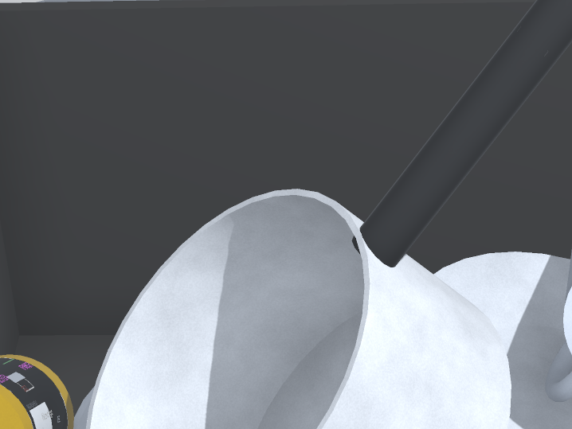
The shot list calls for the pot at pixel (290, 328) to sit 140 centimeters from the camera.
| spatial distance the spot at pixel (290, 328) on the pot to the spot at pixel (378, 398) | 16.5 centimeters |
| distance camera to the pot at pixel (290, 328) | 130.7 centimeters |
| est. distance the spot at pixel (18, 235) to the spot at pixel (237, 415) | 27.5 centimeters |
